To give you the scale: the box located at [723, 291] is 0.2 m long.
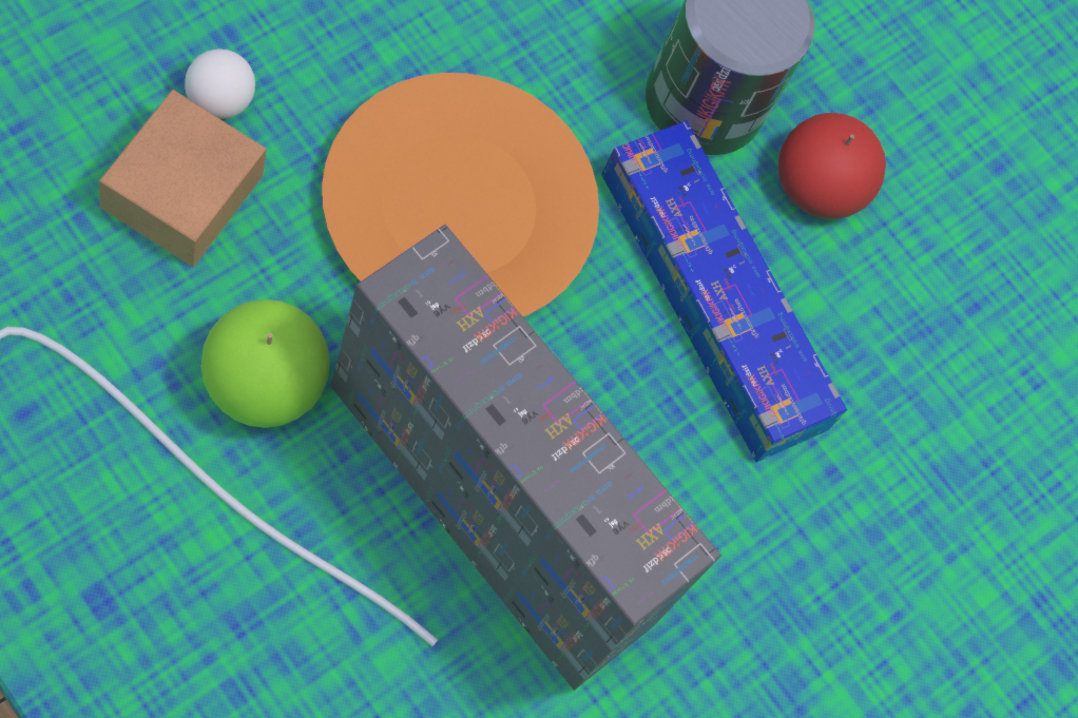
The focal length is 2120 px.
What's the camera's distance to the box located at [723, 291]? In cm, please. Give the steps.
Real size ≈ 20.0 cm (given)
Edge pixels: (641, 138), (804, 441)
Size in pixels = √((804 − 641)² + (441 − 138)²) = 344 px
Depth = focal length × real size / size in pixels = 2120 × 20.0 / 344 = 123.3 cm
